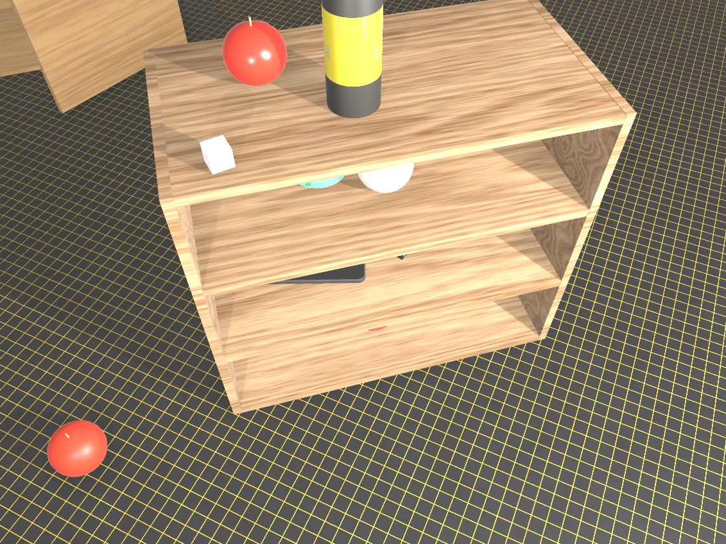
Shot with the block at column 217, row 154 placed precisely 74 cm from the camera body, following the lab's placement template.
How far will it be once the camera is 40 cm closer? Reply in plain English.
Going by the figure you gave, it's 34 cm.

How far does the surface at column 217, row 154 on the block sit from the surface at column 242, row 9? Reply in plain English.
It comes to 149 cm.

